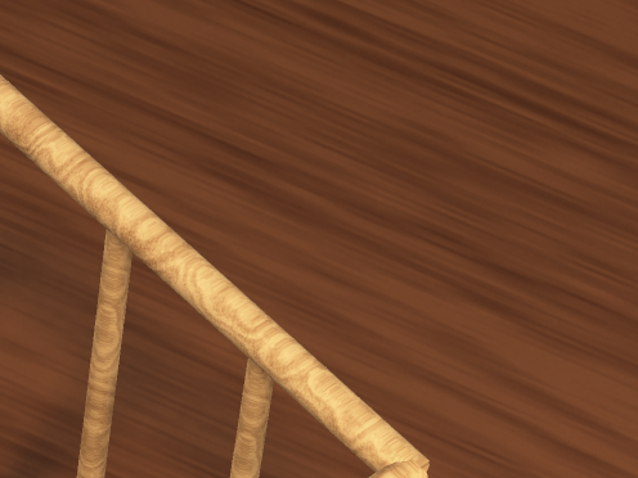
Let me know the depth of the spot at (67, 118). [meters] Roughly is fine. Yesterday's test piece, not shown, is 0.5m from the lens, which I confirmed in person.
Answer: 1.6m
